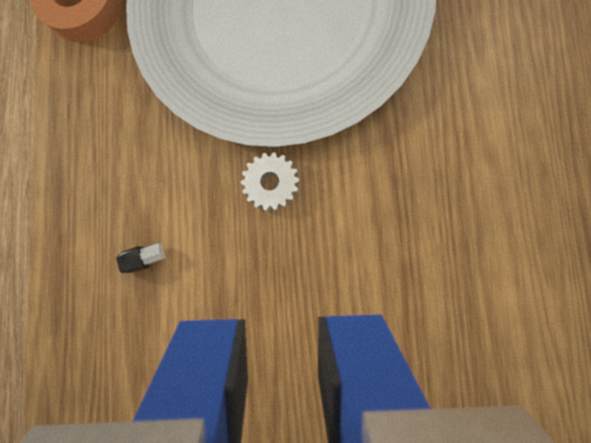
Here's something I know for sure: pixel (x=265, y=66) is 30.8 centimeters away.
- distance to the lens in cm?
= 30.8
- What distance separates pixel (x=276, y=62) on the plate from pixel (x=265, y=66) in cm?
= 0.9
